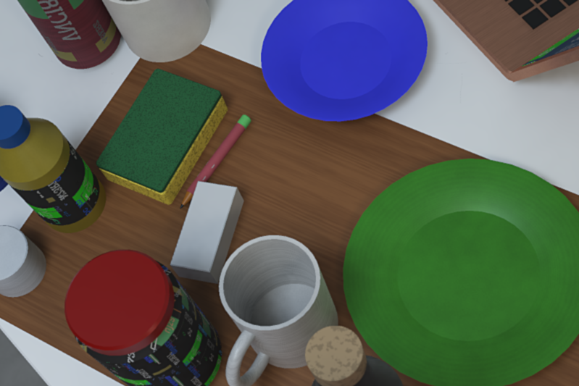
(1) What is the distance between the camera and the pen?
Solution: 793 millimeters
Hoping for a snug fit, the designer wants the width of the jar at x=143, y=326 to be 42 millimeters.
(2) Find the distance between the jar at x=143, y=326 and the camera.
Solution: 609 millimeters
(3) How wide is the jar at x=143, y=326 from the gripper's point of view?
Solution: 75 millimeters
